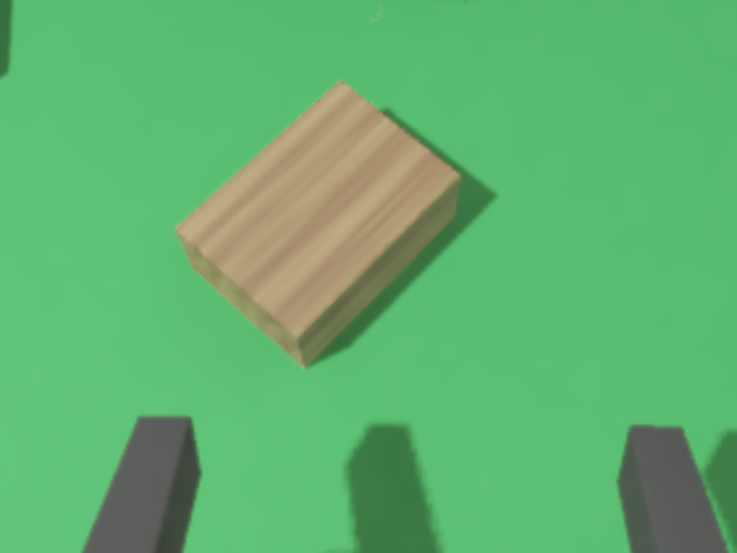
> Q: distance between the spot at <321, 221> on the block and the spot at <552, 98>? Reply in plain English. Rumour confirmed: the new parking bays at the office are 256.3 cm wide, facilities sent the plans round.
The distance is about 7.4 cm.
